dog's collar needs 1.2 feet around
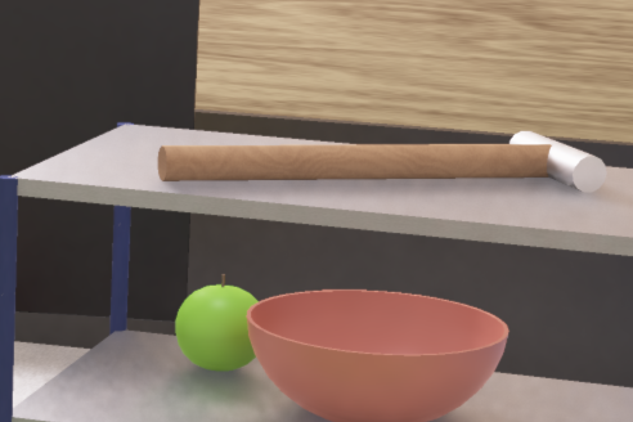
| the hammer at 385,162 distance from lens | 5 feet |
